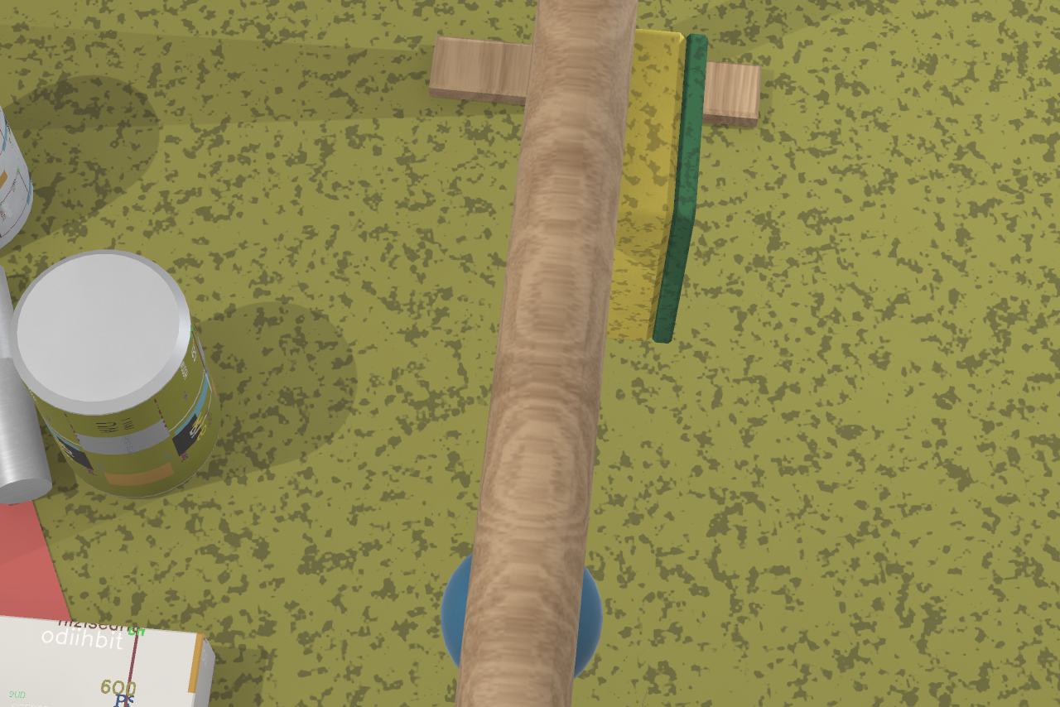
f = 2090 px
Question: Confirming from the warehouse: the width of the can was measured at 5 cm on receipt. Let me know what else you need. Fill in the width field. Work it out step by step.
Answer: Physical size ≈ 5.0 cm (from the question)
Answer: 5.0 cm
